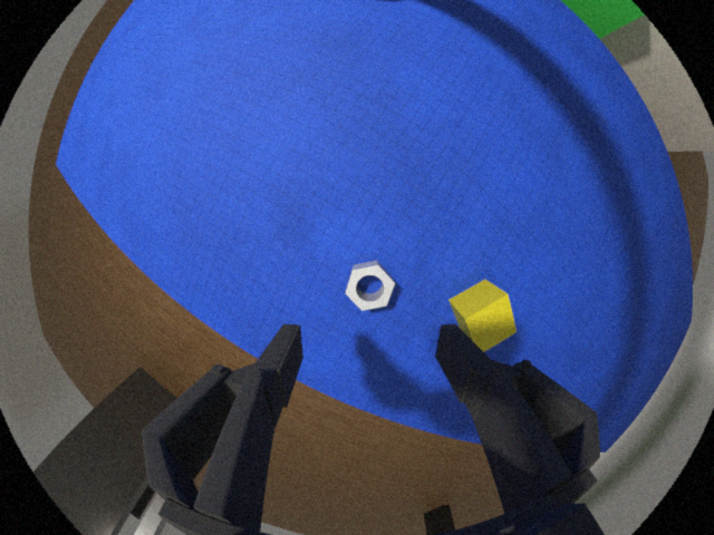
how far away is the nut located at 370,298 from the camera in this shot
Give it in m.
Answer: 0.182 m
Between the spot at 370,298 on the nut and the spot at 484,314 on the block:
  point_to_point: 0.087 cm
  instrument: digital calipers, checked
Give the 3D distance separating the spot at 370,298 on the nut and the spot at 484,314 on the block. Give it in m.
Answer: I think there's been a mix-up: it looks like 0.087 m, not 0.087 cm.
